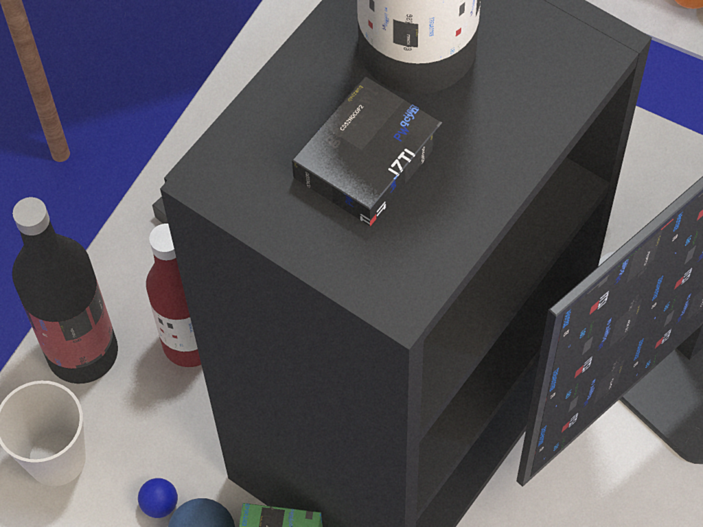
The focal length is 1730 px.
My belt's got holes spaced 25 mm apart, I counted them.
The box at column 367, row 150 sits 1213 mm from the camera.
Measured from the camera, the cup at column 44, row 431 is 1769 mm away.
